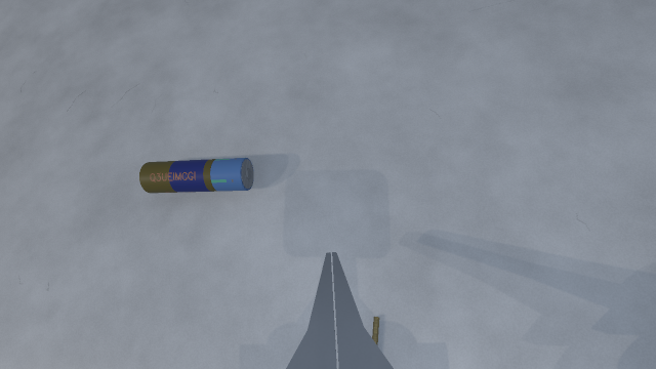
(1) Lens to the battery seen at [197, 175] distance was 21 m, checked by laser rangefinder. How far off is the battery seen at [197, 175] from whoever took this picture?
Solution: It looks closer to 20.8 cm, so I'd double-check that 21 m.
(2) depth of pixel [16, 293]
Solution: Roughly 22.2 cm
